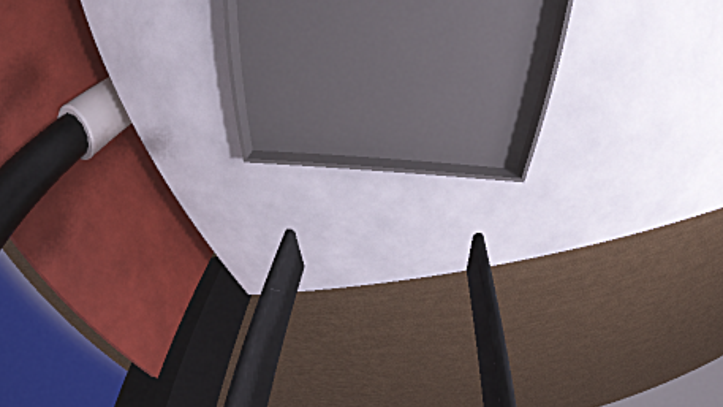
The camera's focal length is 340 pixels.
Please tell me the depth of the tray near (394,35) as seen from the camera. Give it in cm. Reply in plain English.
27.6 cm from the camera.

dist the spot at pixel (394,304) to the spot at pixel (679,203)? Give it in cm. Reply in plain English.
137.6 cm

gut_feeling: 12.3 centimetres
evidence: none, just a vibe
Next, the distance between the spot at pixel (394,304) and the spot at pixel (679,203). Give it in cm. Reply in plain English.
About 137.6 cm apart.

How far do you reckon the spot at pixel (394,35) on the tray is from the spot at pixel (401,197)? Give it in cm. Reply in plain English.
Approximately 18.5 cm.

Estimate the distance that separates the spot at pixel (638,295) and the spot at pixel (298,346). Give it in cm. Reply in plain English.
They're about 210.8 cm apart.

